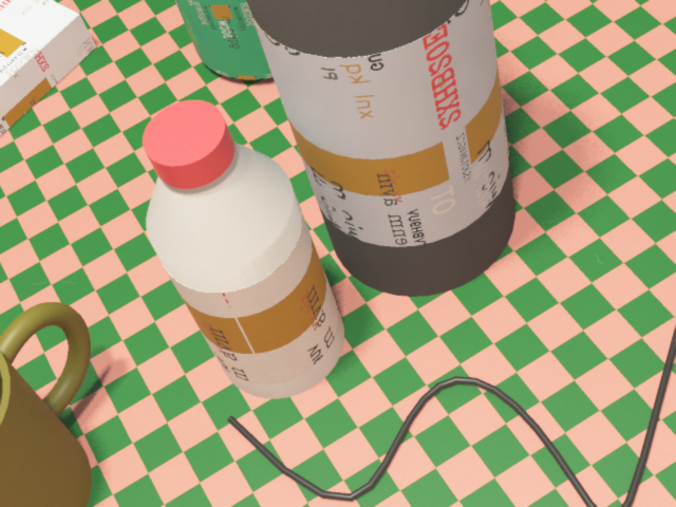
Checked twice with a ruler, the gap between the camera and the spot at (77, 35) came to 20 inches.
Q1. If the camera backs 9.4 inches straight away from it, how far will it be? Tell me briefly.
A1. Going by the figure you gave, it's 29.4 inches.

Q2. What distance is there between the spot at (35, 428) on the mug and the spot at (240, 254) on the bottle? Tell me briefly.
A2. 3.4 inches

